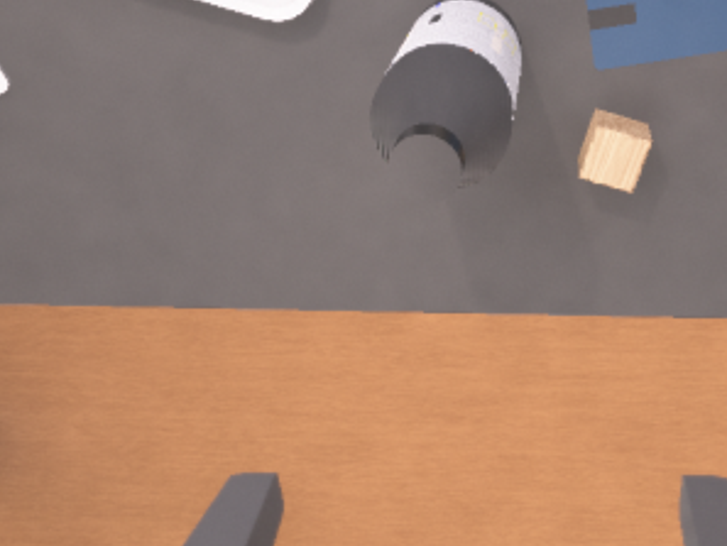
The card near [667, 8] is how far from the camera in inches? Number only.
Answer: 18.6
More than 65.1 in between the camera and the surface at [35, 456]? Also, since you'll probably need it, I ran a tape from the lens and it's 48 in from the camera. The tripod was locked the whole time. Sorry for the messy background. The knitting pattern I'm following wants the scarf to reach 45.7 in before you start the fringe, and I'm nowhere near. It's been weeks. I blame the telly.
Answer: no
